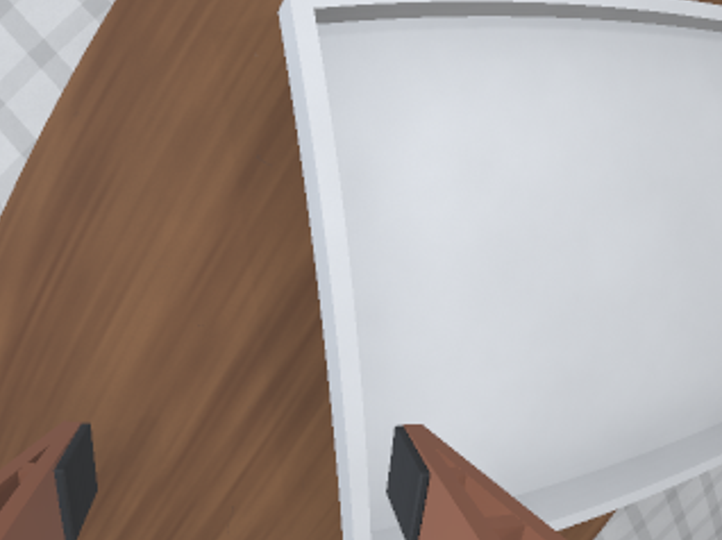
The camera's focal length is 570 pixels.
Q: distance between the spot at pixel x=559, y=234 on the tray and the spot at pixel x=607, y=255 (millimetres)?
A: 27 mm
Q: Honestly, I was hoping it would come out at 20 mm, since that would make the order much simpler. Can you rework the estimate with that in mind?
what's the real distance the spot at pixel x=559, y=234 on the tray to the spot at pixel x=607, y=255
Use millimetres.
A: 27 mm
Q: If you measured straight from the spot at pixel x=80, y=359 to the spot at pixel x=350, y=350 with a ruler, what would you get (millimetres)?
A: 95 mm
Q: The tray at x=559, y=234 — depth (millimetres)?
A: 213 mm
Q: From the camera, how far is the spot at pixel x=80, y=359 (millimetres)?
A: 180 mm
